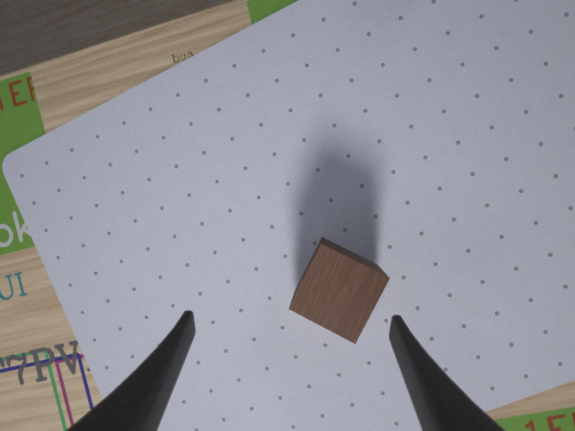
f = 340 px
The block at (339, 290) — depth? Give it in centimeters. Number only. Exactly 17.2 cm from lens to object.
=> 17.2
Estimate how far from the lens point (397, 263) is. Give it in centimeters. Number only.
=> 20.6
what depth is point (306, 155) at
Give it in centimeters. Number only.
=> 21
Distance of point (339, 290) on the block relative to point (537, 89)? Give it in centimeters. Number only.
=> 16.4
